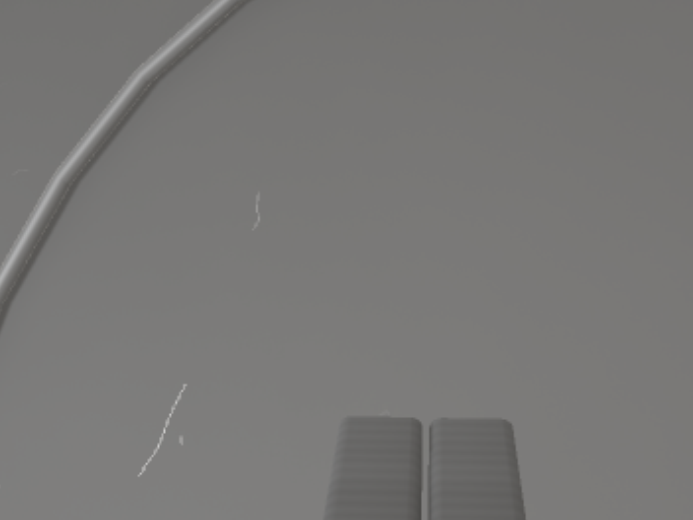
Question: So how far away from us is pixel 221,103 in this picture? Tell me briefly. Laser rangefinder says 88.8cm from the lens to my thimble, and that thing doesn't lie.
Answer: Estimated at 19.8cm.

